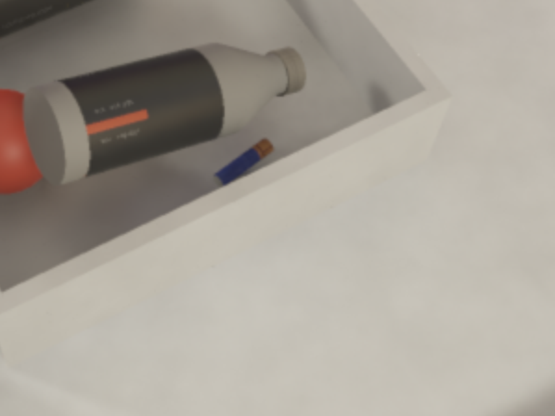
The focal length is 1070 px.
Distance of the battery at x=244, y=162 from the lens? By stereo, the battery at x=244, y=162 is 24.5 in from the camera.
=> 24.5 in
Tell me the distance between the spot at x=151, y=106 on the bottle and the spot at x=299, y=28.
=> about 6.6 in
